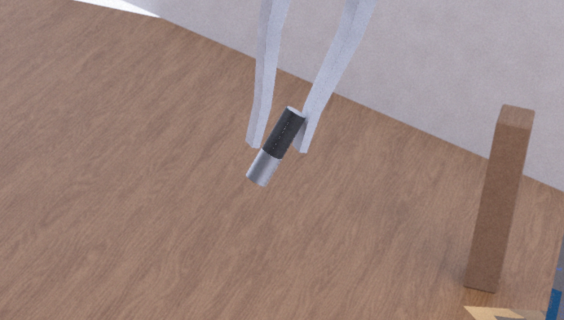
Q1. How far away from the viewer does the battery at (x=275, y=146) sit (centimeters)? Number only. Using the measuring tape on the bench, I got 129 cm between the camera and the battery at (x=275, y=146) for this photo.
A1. 129

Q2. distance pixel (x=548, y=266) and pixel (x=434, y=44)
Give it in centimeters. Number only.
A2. 91

